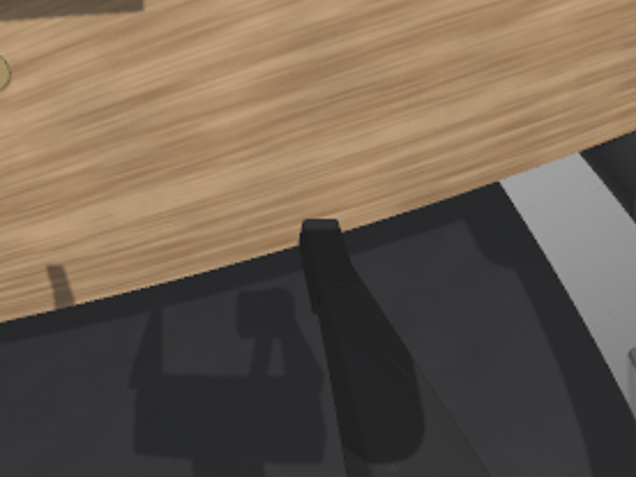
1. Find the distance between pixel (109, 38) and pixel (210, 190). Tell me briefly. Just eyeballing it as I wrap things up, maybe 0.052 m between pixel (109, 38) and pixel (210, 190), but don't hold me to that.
The distance is about 0.089 m.
